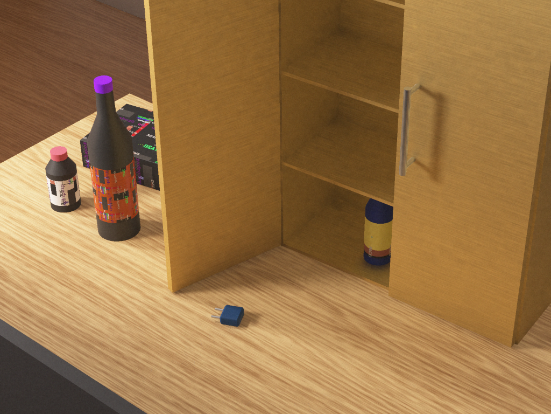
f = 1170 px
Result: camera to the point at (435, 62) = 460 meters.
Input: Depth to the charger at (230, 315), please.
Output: Around 1.87 meters.
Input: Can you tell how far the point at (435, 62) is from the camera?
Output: It looks closer to 1.64 meters, so I'd double-check that 460 meters.
